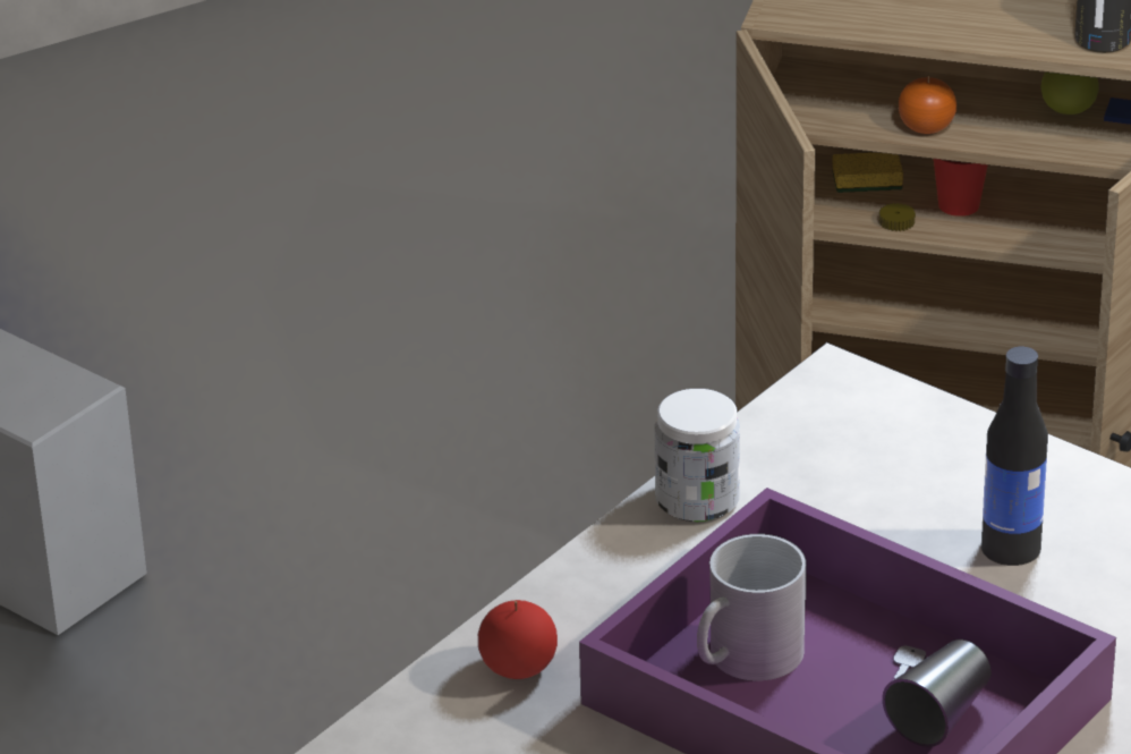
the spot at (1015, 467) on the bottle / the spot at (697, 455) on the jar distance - 1 foot.
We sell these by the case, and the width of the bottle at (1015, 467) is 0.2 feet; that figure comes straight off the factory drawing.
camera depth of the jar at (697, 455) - 12.4 feet.
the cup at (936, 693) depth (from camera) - 11.4 feet.
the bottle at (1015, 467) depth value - 12.1 feet.
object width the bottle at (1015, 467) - 0.2 feet.
